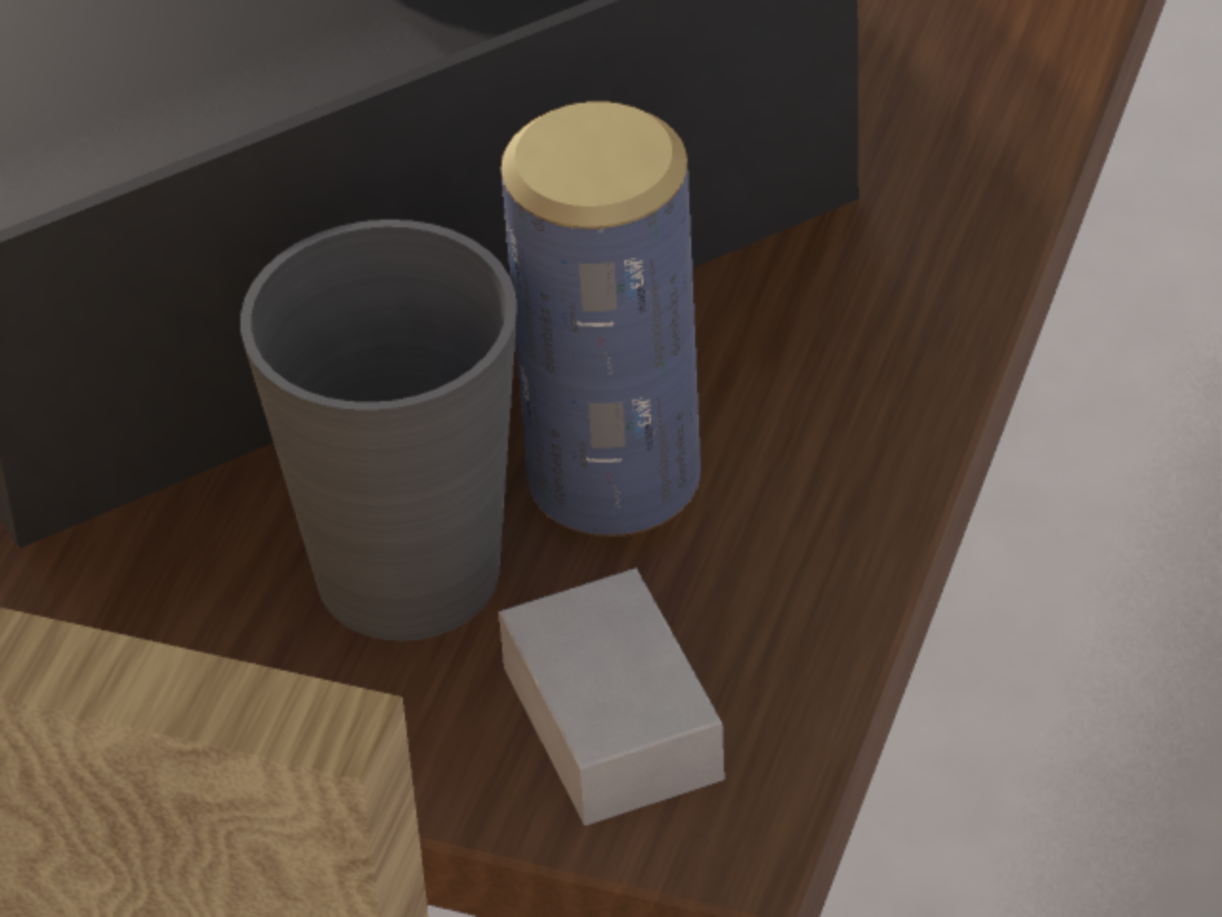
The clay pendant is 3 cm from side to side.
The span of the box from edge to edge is 5 cm.
